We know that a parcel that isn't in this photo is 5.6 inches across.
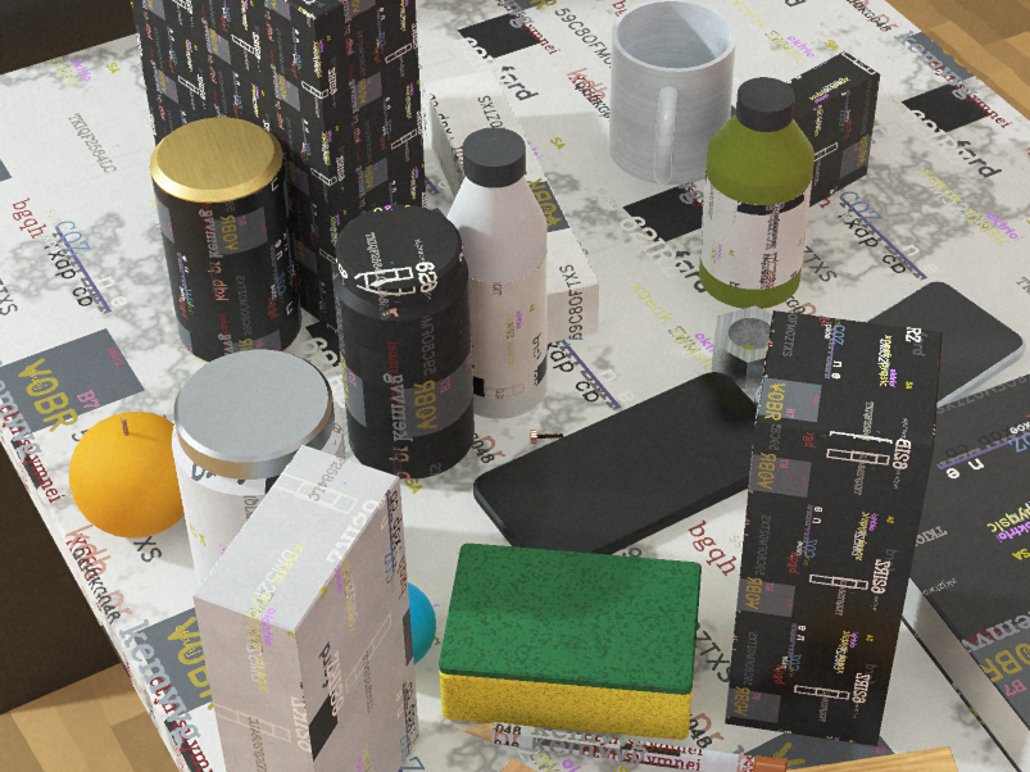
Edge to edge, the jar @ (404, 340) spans 2.5 inches.
